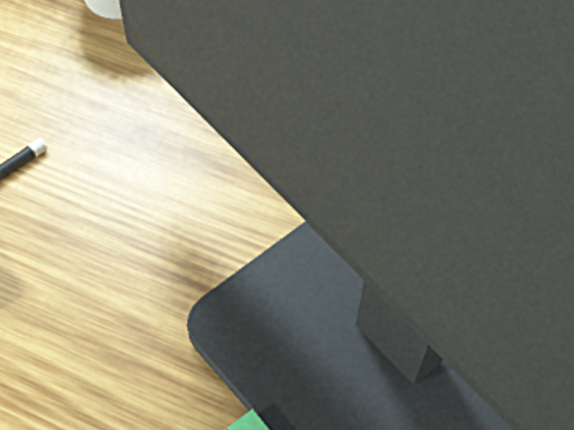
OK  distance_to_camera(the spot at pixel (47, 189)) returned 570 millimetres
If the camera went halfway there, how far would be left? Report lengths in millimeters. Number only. 285
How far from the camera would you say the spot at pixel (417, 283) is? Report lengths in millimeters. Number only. 410
